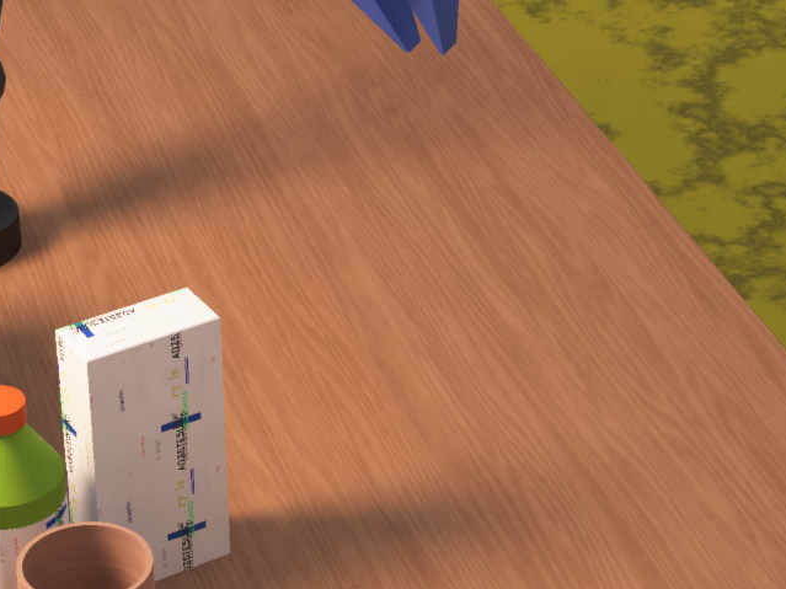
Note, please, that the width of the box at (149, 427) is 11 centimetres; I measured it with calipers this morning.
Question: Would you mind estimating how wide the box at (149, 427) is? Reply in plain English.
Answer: Edge to edge, the box at (149, 427) spans 11 centimetres.

